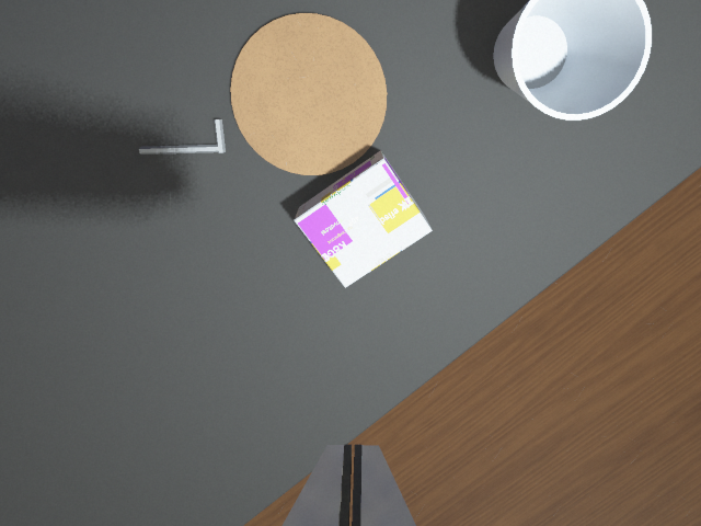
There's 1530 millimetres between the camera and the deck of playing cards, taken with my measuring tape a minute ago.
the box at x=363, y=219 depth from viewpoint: 354 millimetres
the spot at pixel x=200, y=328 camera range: 423 millimetres
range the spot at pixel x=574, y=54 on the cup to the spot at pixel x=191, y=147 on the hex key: 256 millimetres
